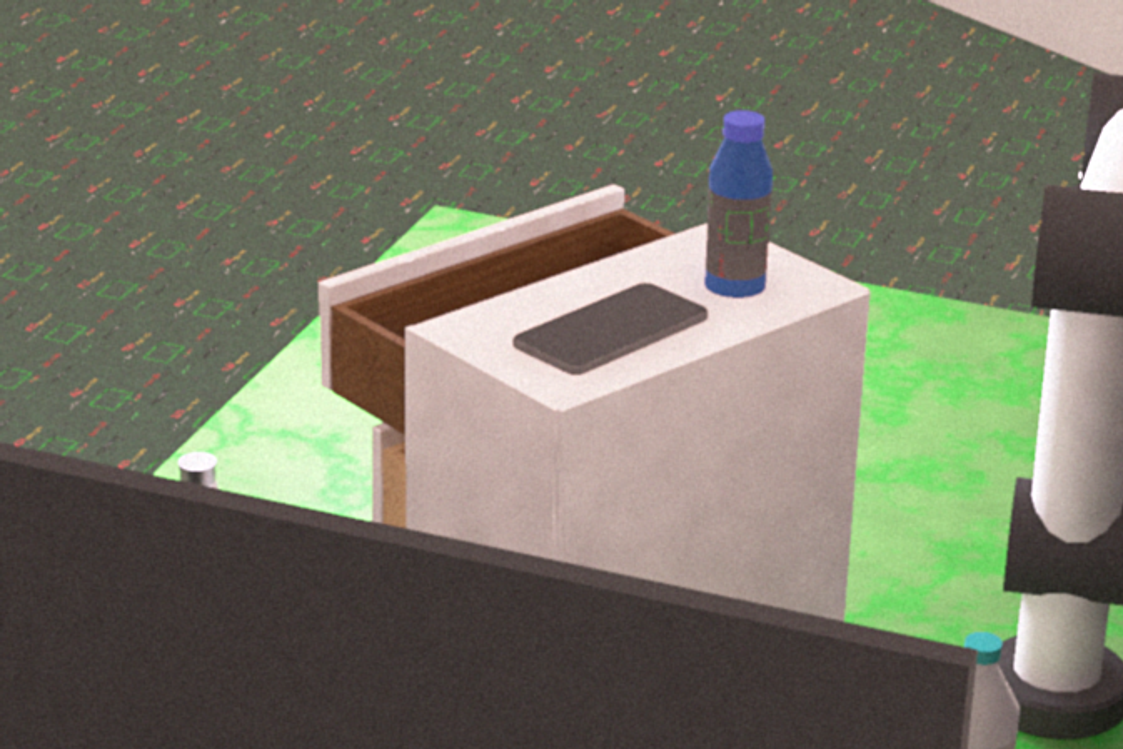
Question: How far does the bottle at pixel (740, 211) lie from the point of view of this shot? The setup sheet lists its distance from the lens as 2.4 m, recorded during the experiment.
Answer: The depth is 2.4 m.

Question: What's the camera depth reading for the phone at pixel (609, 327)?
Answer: 2.36 m.

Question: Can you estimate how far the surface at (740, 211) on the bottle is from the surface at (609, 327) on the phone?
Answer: I get 0.14 m.

